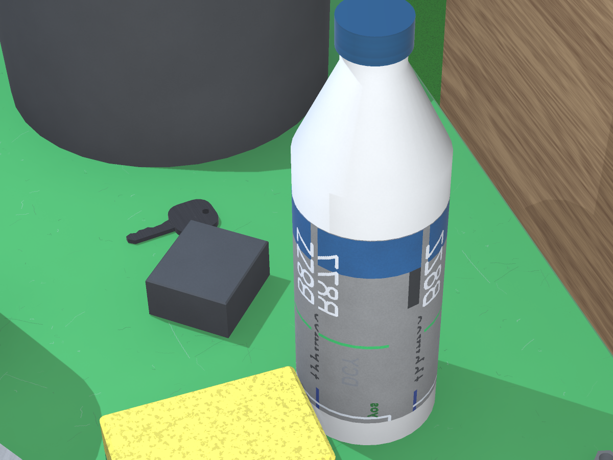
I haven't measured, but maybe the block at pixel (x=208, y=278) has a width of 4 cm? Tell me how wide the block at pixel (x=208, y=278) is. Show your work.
Depth ≈ 68.5 cm
Endpoints: (159, 262), (257, 292)
Span in pixels = √((257 - 159)² + (292 - 262)²) = 102 px
Focal length ≈ 1380 px
Physical span = depth · span in pixels / focal length = 68.5 · 102 / 1380 = 5.1 cm
